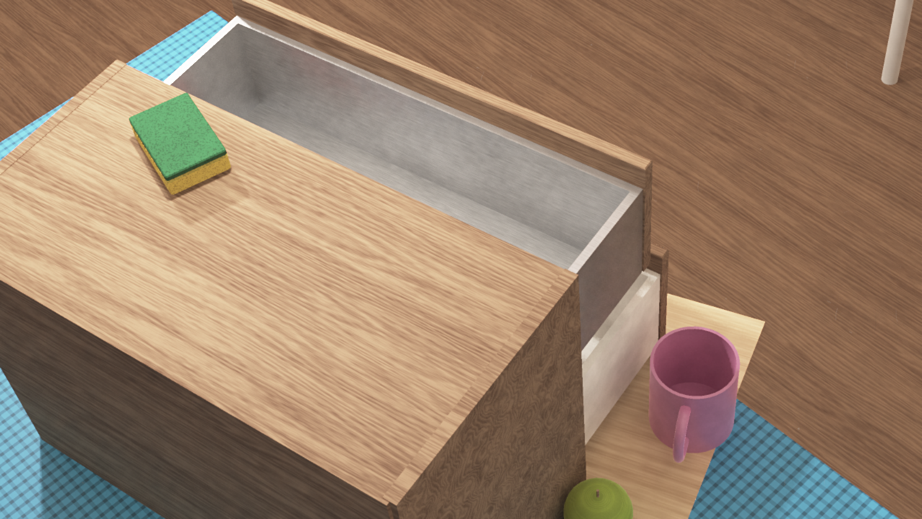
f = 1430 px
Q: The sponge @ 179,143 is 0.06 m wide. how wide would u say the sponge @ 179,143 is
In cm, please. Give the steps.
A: Real span ≈ 6.0 cm (your figure)
No estimate is needed, so the answer is 6.0 cm.
